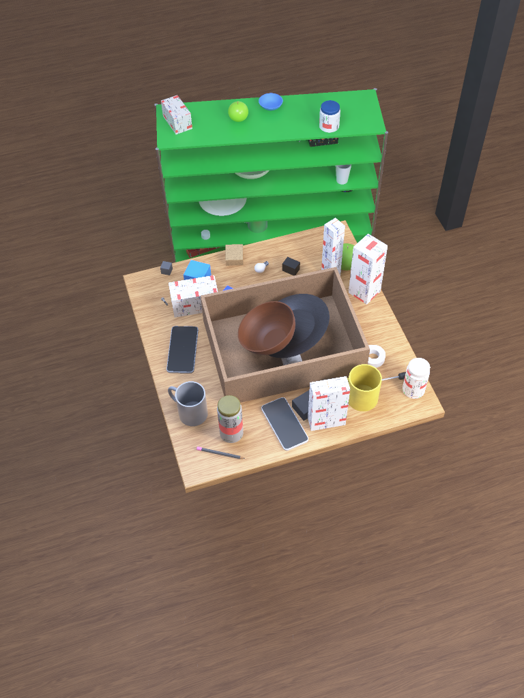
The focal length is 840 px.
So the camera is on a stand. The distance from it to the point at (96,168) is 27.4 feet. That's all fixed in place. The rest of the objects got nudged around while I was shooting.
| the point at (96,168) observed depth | 27.4 feet. |
